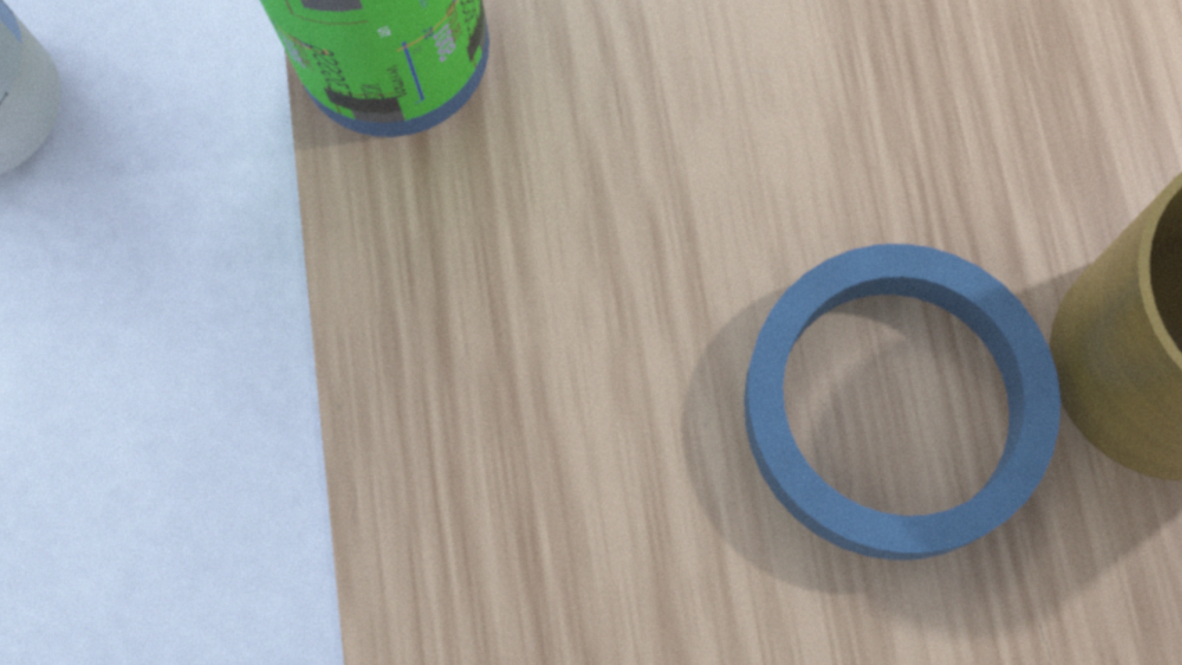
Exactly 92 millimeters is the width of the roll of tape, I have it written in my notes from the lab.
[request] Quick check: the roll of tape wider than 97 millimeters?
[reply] no
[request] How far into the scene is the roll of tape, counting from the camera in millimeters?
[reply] 497 millimeters from the camera.
